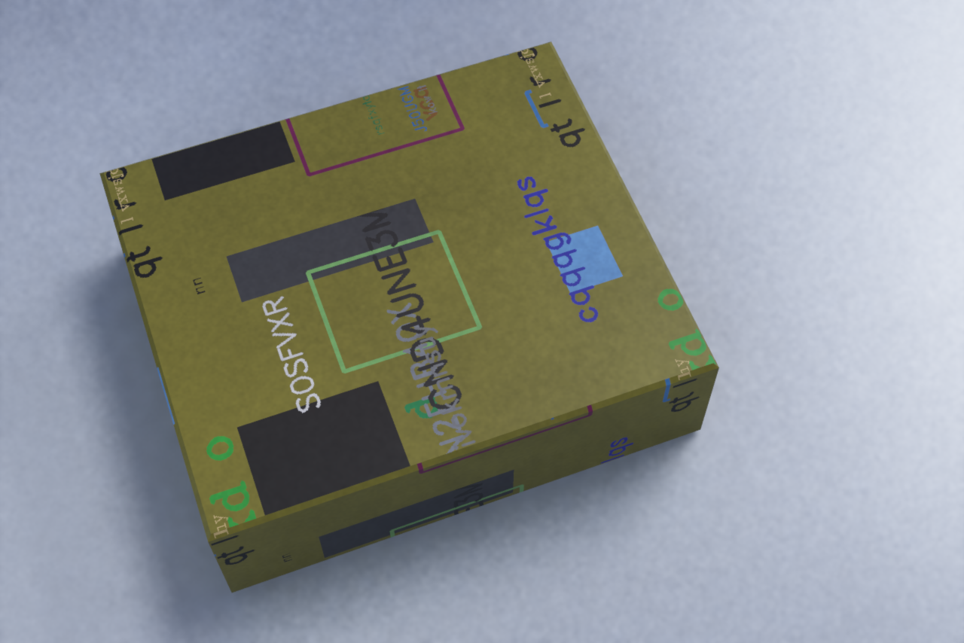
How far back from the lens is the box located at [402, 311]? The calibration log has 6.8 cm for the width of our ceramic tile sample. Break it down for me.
True span ~ 8.7 cm
Opposite edges: (162, 384), (653, 239)
Span in pixels = sqrt((653 - 162)**2 + (384 - 239)**2) = 512 px
Focal length ~ 1440 px
Distance = focal length * true span / span in pixels = 1440 * 8.7 / 512 = 24.5 cm
